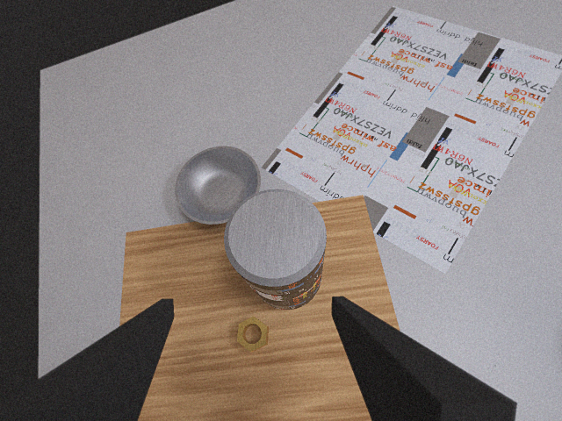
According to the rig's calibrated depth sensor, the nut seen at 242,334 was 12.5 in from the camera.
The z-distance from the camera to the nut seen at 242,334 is 12.5 in.
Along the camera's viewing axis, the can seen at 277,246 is 8.8 in out.
